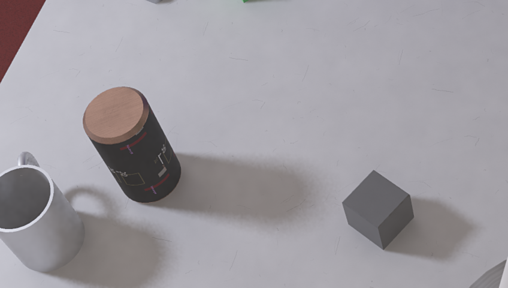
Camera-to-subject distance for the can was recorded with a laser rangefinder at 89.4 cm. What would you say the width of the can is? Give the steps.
Depth = 89.4 cm, as given
Endpoints: (103, 160), (162, 129)
Apparent span = √((162 − 103)² + (160 − 129)²) = 67 px
Focal length ≈ 1040 px
Physical span = depth × apparent span ÷ focal length = 89.4 × 67 ÷ 1040 = 5.8 cm
